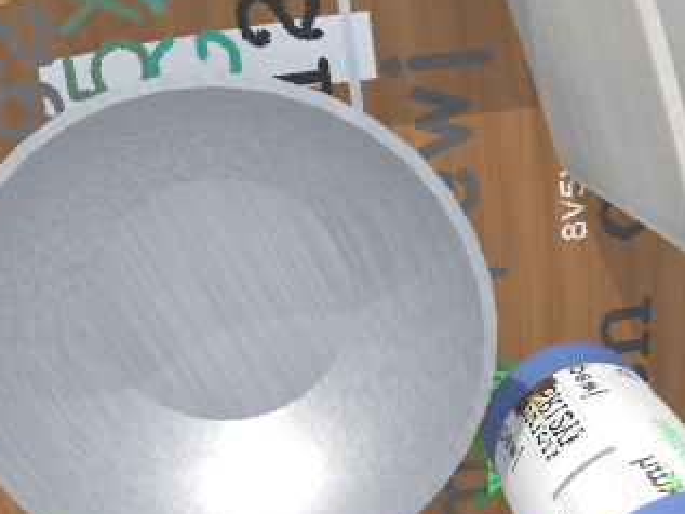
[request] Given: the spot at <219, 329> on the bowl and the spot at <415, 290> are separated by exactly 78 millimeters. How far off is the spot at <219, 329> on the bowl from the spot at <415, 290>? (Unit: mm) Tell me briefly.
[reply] 78 millimeters, going by the figure you gave.
